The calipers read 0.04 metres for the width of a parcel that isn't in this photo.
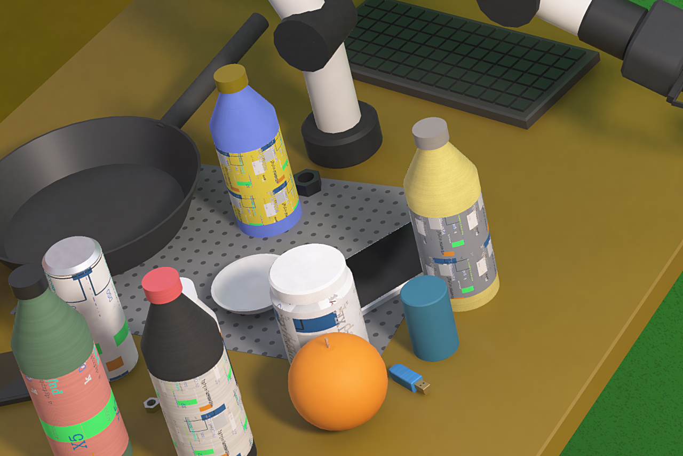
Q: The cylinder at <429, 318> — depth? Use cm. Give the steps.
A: Actual size ≈ 4.0 cm
Edges: (406, 323), (452, 313)
Apparent size = √((452 - 406)² + (323 - 313)²) = 47 px
Focal length ≈ 2000 px
Distance from the camera = focal length · actual size / apparent size = 2000 · 4.0 / 47 = 170.2 cm
